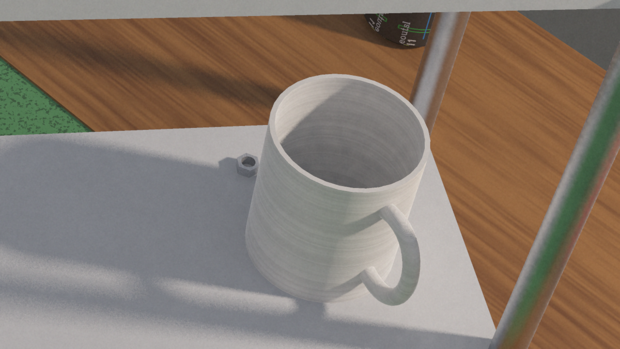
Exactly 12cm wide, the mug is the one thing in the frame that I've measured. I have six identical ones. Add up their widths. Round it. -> 72cm
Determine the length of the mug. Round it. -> 17cm
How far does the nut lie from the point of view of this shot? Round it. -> 127cm
